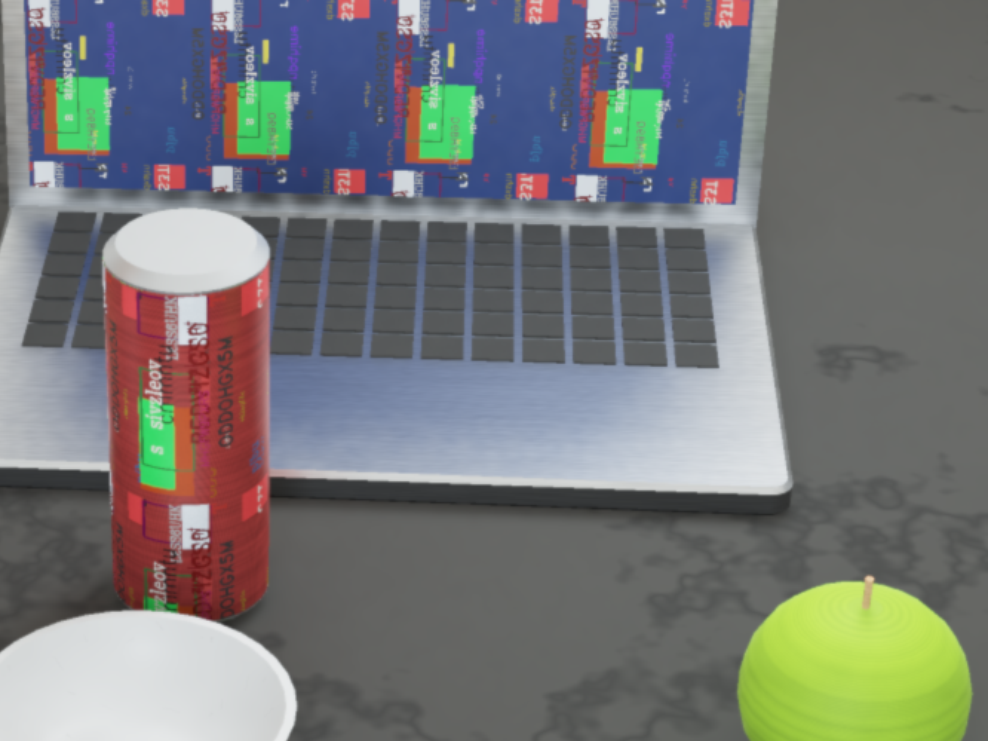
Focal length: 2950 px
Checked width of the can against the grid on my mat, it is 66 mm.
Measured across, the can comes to 66 mm.
